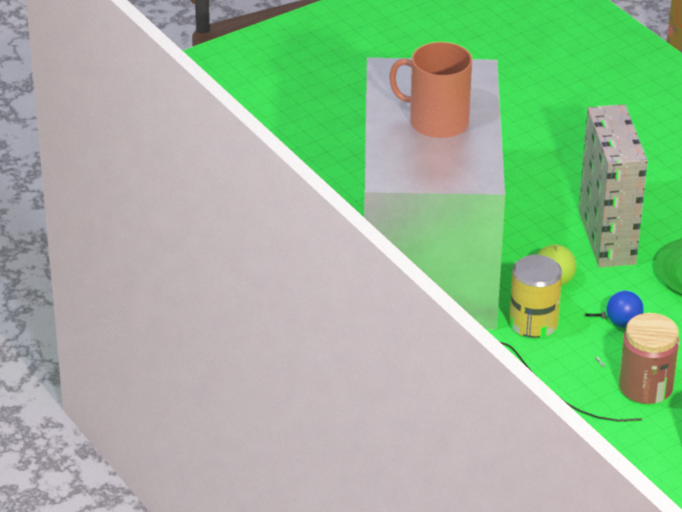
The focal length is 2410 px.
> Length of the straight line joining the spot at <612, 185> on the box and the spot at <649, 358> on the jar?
The segment joining the spot at <612, 185> on the box and the spot at <649, 358> on the jar has a length of 0.33 m.
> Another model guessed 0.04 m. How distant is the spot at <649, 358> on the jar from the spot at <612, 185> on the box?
The segment joining the spot at <612, 185> on the box and the spot at <649, 358> on the jar has a length of 0.33 m.
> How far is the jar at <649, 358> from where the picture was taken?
The camera sees the jar at <649, 358> at a depth of 3.48 m.
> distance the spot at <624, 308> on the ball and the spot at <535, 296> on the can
Straight-line distance, the spot at <624, 308> on the ball to the spot at <535, 296> on the can: 0.14 m.
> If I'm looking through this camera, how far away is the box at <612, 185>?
The box at <612, 185> has a depth from the camera of 3.68 m.
